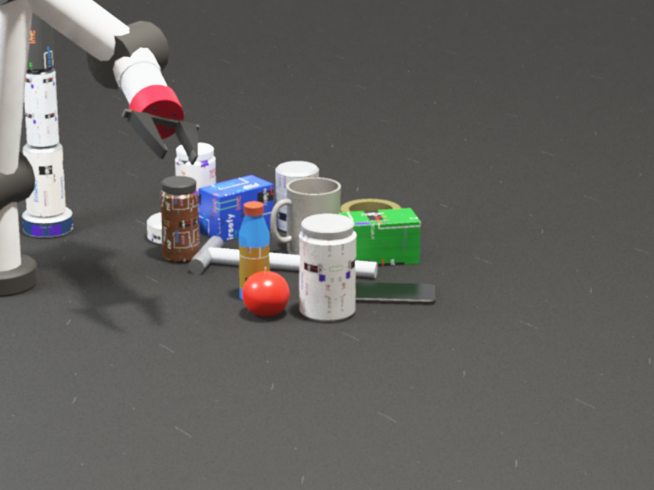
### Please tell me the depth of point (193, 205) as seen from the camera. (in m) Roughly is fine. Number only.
2.8

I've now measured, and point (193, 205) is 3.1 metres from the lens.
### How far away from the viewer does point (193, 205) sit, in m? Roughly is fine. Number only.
3.1

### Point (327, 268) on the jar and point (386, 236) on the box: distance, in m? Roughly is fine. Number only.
0.3

